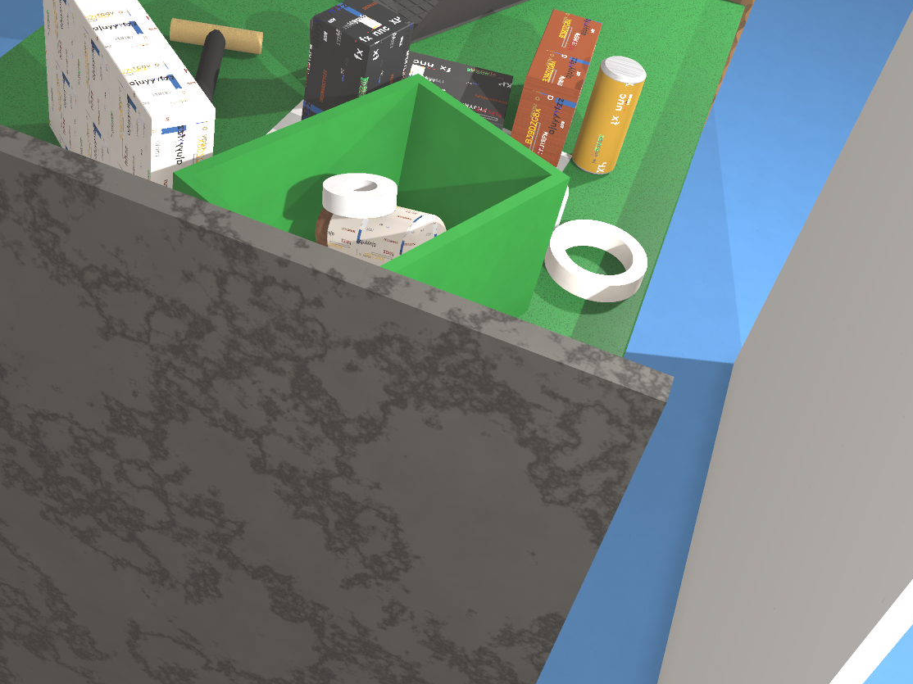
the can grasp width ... 0.05 m
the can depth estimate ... 1.36 m
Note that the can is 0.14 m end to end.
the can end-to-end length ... 0.14 m
